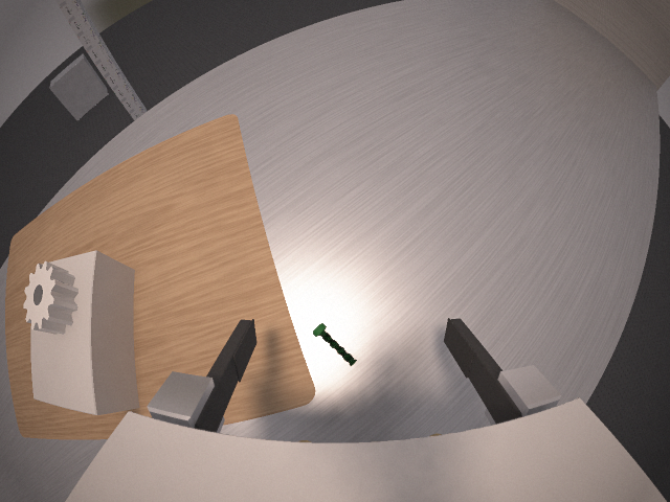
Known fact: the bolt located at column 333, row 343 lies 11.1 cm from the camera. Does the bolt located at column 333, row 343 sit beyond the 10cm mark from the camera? yes
